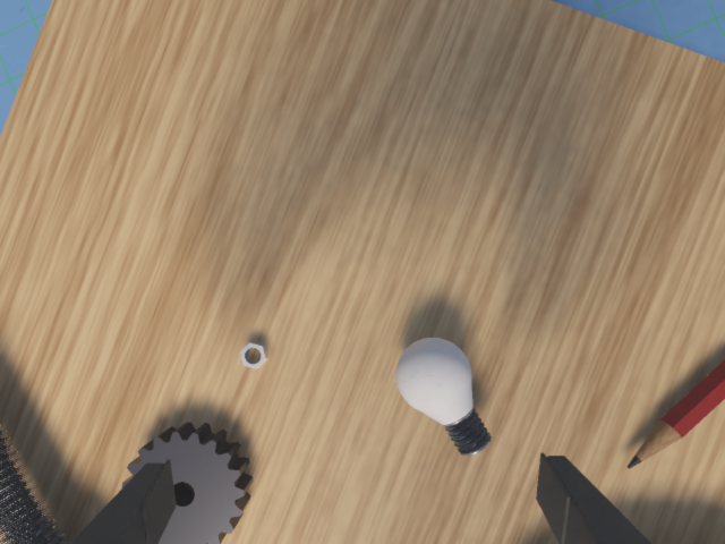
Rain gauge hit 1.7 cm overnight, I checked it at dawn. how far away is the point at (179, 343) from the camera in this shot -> 20.2 cm
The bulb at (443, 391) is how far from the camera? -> 16.9 cm
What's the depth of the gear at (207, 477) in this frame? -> 18.8 cm
